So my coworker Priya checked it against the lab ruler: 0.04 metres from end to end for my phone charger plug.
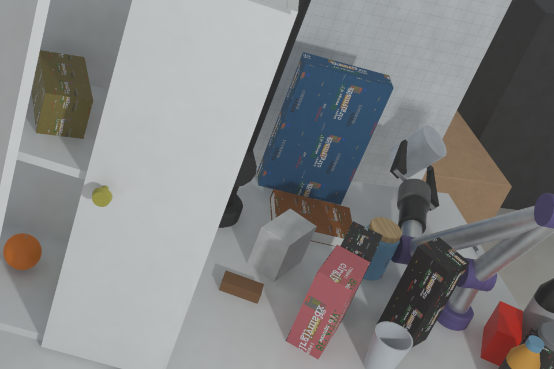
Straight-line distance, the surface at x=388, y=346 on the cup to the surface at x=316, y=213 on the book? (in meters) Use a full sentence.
The Euclidean distance from the surface at x=388, y=346 on the cup to the surface at x=316, y=213 on the book measures 0.43 metres.
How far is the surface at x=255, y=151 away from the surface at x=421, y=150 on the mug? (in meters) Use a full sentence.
The vector from the surface at x=421, y=150 on the mug to the surface at x=255, y=151 has a length of 0.39 metres.
